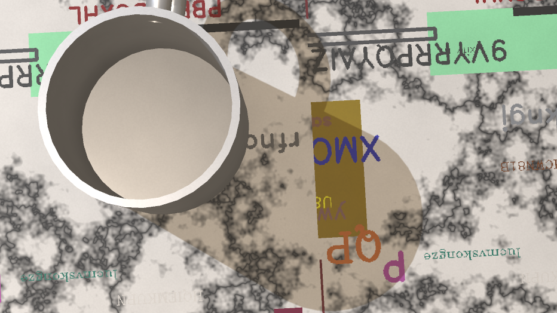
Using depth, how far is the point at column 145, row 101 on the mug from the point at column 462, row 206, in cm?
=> around 14.3 cm
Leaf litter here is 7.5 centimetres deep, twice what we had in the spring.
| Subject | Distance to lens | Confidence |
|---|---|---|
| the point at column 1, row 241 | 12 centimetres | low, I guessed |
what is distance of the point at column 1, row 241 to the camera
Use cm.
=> around 61.6 cm
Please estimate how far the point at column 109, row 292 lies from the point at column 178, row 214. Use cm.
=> around 4.5 cm
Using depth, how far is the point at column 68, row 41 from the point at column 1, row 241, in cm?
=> around 12.5 cm
